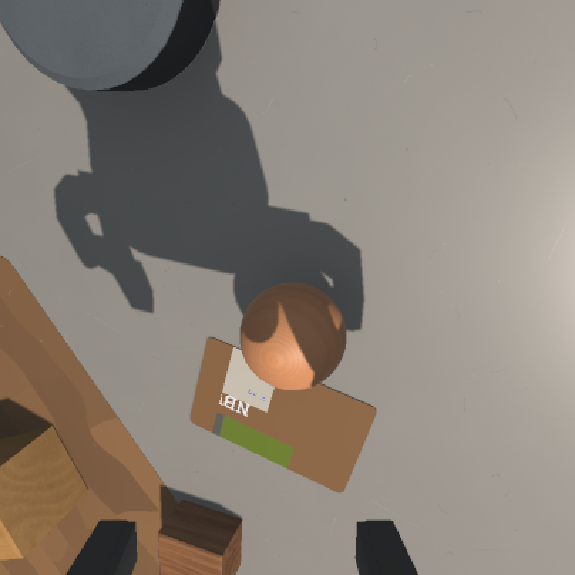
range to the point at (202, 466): 27.6 centimeters
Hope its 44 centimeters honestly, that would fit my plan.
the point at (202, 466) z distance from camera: 27.6 centimeters
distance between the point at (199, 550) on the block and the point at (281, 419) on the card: 8.2 centimeters
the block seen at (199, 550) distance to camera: 25.9 centimeters
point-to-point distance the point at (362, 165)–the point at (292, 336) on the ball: 7 centimeters
